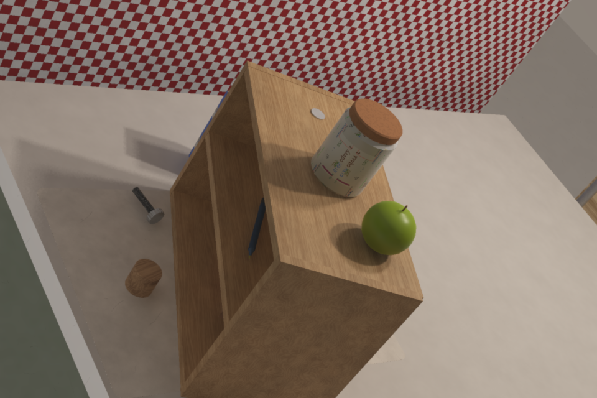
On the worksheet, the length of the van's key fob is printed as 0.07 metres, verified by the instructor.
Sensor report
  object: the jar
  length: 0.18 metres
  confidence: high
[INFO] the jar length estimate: 0.18 metres
